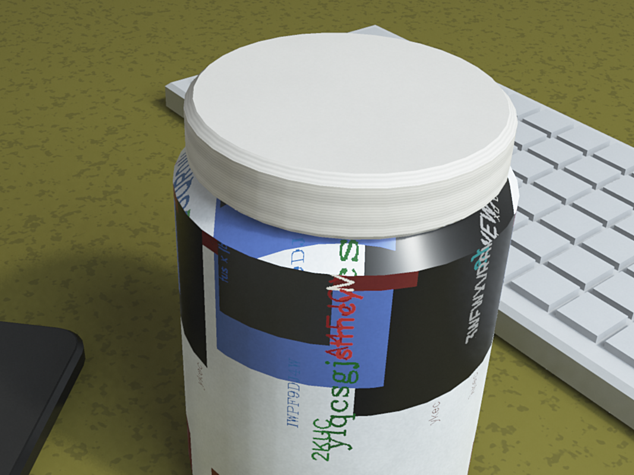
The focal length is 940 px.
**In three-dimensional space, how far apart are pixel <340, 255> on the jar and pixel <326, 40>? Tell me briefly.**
It comes to 6.8 centimetres.

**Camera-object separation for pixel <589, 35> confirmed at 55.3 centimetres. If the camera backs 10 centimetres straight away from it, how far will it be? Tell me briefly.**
That would be 65.3 centimetres.

